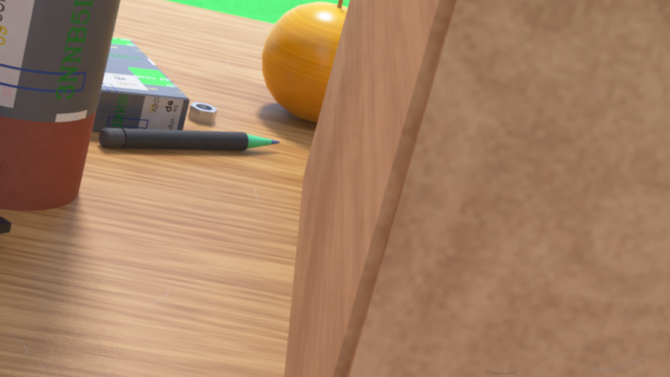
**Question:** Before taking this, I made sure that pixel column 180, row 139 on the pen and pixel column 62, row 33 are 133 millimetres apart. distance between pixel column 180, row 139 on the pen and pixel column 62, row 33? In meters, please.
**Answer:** 0.133 m

